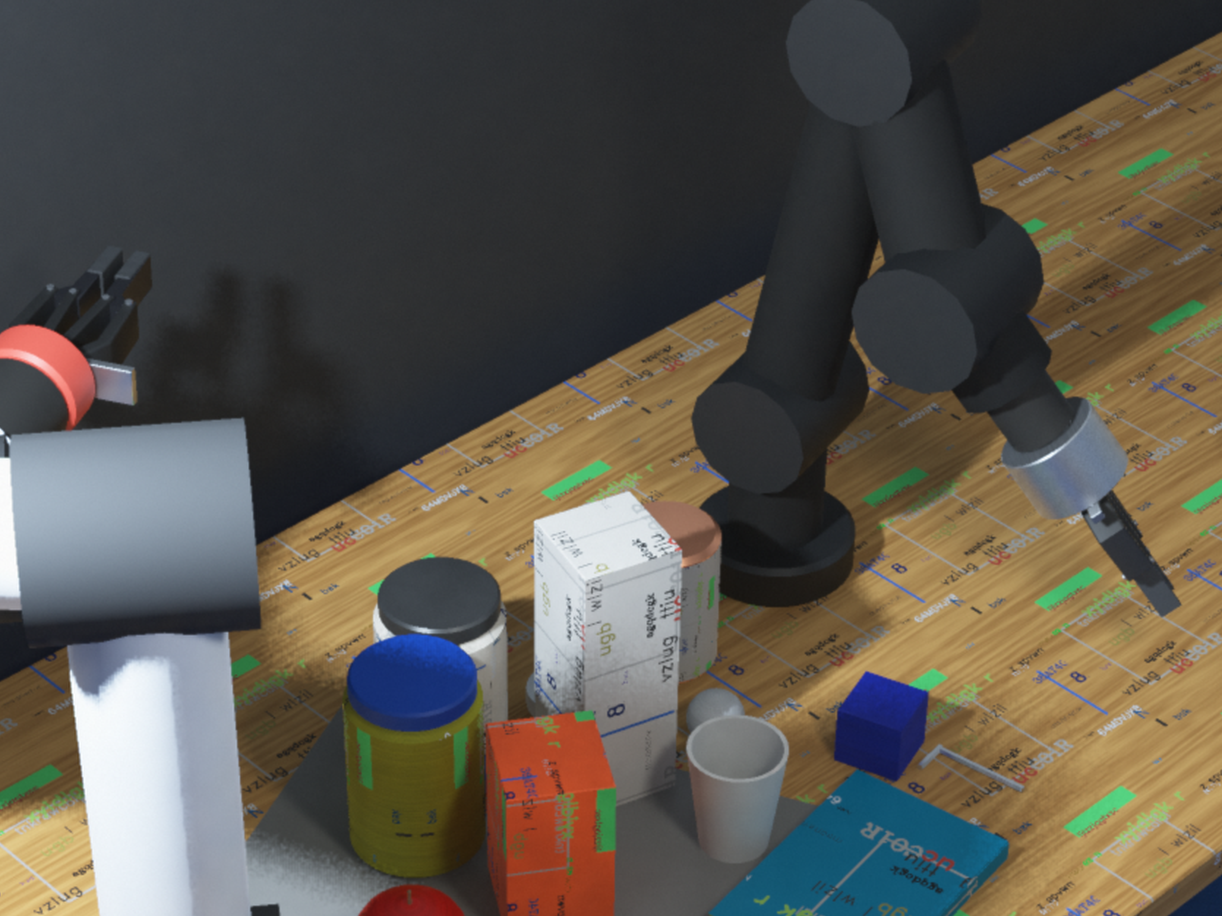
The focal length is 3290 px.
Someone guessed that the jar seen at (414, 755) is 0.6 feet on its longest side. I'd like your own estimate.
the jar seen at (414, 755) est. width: 0.3 feet.
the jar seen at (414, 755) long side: 0.5 feet.
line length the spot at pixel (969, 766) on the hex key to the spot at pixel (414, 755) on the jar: 1.3 feet.
